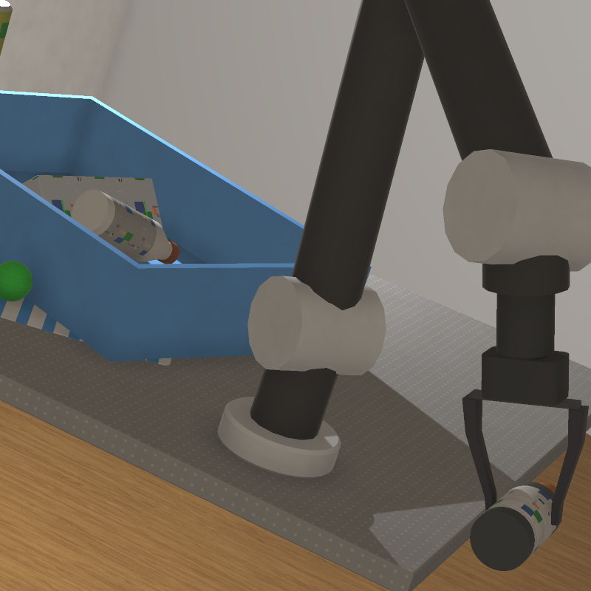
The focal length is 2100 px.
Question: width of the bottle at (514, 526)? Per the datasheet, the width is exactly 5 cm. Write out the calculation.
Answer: True size ~ 5.0 cm (given)
Answer: 5.0 cm
